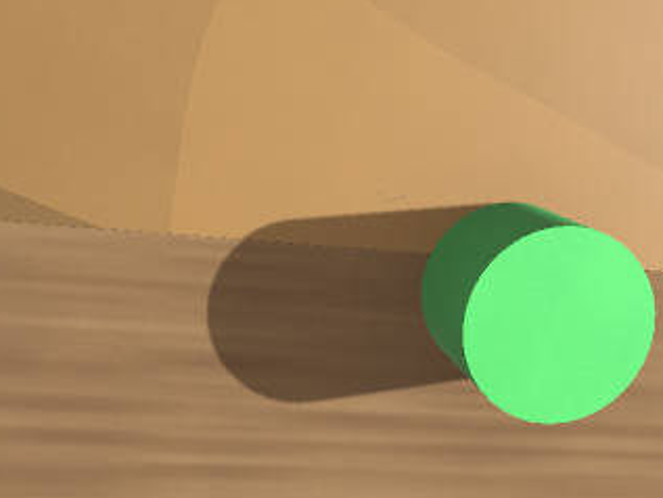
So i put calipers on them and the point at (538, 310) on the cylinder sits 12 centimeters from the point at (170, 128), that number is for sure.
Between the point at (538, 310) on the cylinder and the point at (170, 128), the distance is 12 centimeters.
